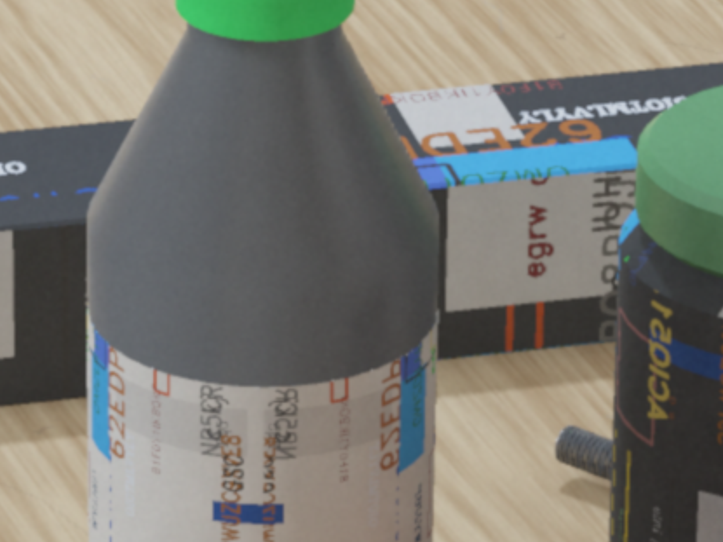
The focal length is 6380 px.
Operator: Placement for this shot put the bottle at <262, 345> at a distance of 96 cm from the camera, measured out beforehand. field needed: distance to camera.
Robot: 96 cm
